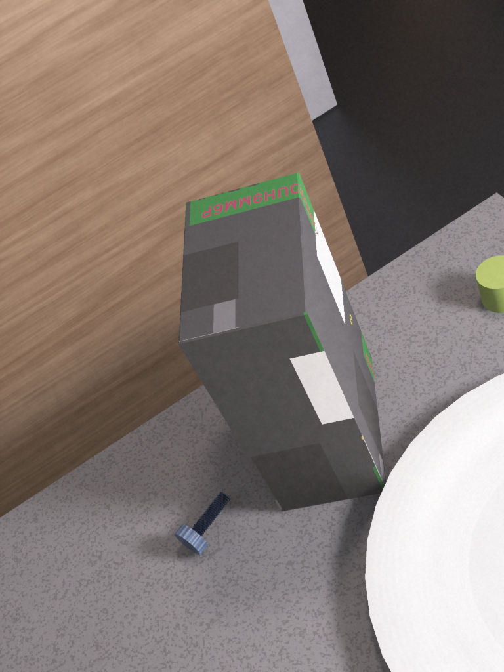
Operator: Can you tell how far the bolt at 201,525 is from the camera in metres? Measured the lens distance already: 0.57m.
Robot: Seen from the camera, the bolt at 201,525 lies at a depth of 0.57m.
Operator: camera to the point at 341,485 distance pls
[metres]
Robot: Relative to the camera, the point at 341,485 sits at a depth of 0.551m.
